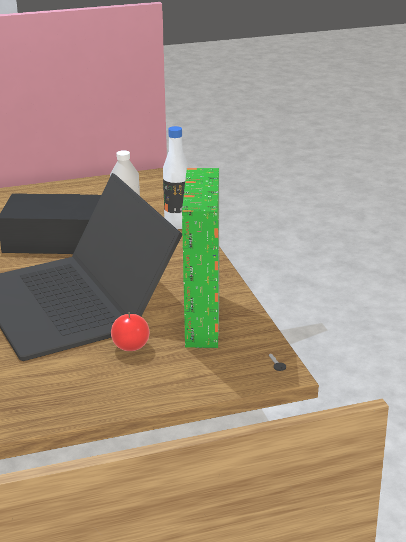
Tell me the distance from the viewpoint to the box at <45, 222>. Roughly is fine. 2 m
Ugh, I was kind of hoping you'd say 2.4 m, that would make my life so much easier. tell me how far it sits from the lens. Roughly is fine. 2 m
